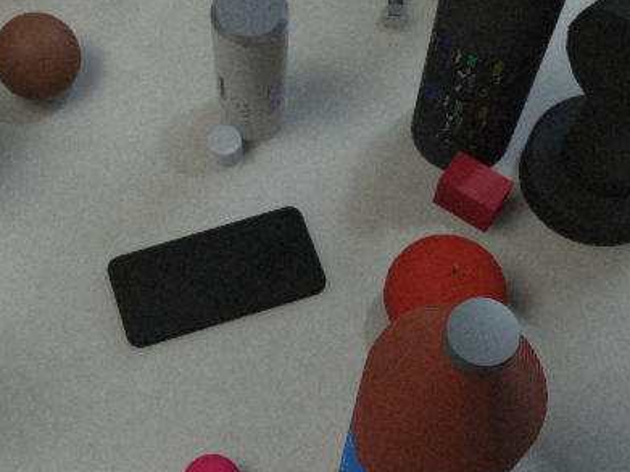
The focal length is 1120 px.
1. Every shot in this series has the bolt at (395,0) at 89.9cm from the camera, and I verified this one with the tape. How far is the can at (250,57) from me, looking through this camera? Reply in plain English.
The can at (250,57) sits 75.1cm from the camera.
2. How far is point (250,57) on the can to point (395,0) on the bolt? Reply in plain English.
The Euclidean distance from point (250,57) on the can to point (395,0) on the bolt measures 19.5cm.
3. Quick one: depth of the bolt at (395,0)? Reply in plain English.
The bolt at (395,0) sits 89.9cm from the camera.
